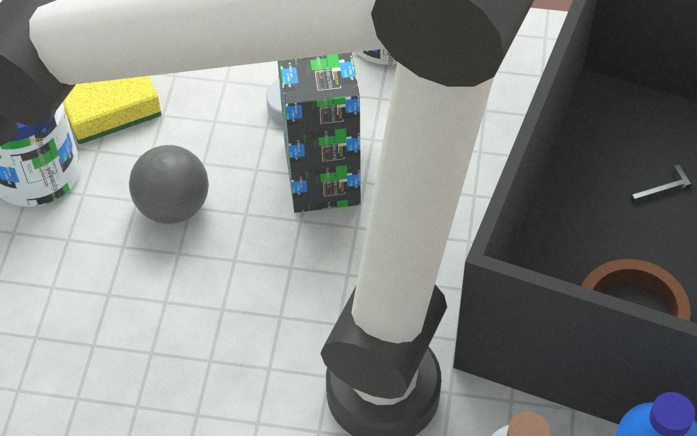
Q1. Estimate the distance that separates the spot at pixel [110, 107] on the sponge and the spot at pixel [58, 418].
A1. 31.8 centimetres

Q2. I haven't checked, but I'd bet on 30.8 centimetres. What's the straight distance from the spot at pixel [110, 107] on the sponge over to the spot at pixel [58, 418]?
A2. 31.8 centimetres

